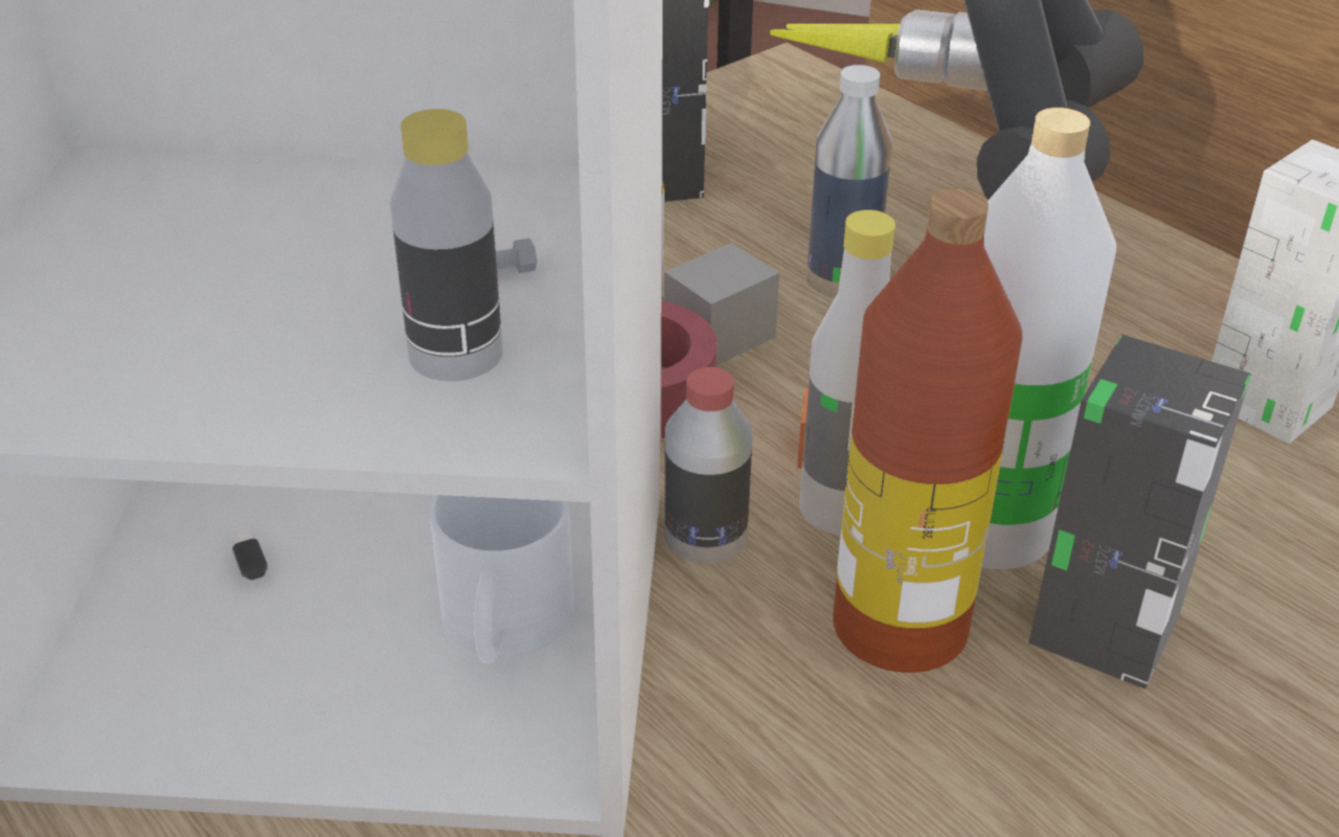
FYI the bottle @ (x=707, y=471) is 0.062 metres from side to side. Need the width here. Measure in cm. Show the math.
True size ≈ 6.2 cm (as stated)
Answer: 6.2 cm
